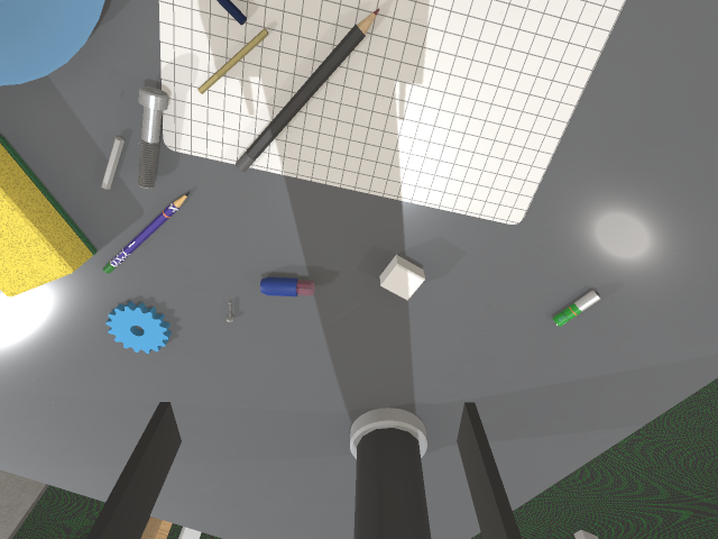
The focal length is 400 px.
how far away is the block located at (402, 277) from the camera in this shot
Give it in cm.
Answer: 35 centimetres.
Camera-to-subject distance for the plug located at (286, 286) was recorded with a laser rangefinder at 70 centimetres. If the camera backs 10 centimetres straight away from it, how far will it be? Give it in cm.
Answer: 80 centimetres.
